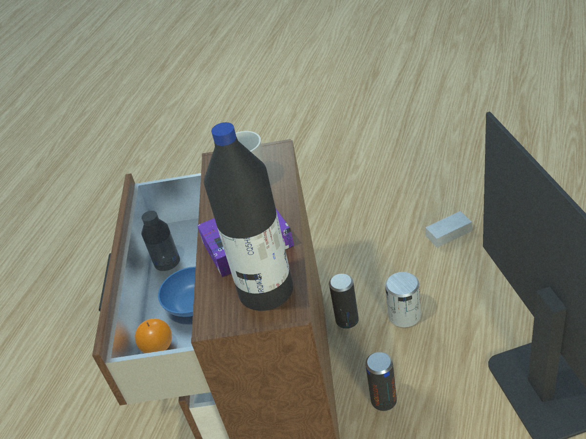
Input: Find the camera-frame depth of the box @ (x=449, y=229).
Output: approximately 179 cm
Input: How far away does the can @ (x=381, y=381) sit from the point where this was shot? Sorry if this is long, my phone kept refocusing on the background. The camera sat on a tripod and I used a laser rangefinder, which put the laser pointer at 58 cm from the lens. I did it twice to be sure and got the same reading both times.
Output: approximately 140 cm
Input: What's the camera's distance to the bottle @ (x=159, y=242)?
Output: approximately 138 cm
